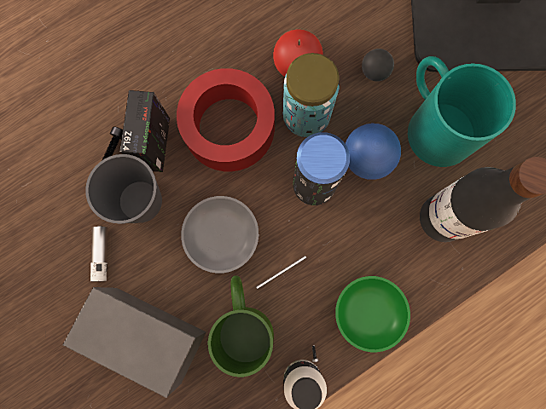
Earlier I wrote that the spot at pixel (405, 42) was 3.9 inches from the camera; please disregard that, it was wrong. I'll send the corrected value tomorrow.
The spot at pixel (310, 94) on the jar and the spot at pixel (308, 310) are 10 inches apart.
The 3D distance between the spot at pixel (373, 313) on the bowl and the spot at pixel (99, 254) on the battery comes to 13.1 inches.
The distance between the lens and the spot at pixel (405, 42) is 26.4 inches.
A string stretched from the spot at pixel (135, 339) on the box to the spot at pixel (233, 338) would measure 4.8 inches.
